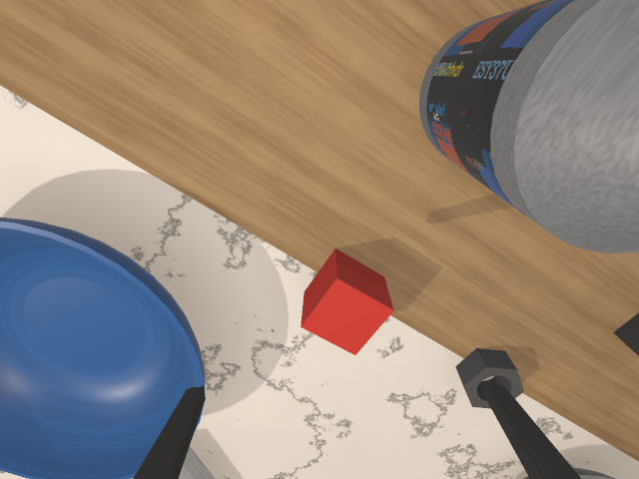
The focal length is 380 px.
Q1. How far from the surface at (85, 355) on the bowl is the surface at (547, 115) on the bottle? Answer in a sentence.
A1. In the real scene, the surface at (547, 115) on the bottle and the surface at (85, 355) on the bowl are separated by 28 cm, point to point.

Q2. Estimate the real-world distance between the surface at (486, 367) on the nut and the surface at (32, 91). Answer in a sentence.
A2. The surface at (486, 367) on the nut and the surface at (32, 91) are 28 cm apart.

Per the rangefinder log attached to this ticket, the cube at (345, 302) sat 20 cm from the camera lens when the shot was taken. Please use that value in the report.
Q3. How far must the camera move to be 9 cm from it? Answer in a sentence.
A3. Going by the figure you gave, it's 11 cm.

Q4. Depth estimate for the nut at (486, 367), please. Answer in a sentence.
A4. The range from the camera to the nut at (486, 367) is 24 cm.

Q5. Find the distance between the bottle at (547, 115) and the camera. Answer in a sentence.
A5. The bottle at (547, 115) is at a depth of 9 cm.

